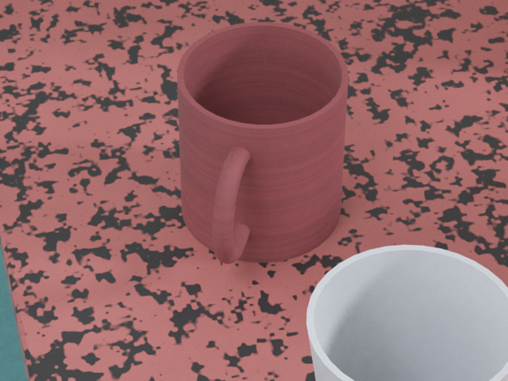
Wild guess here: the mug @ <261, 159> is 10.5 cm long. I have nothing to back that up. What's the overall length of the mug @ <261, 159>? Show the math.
Distance ≈ 82.4 cm
Edge pixels: (260, 21), (268, 262)
Span in pixels = √((268 - 260)² + (262 - 21)²) = 241 px
Focal length ≈ 1630 px
Physical span = distance × span in pixels / focal length = 82.4 × 241 / 1630 = 12.2 cm
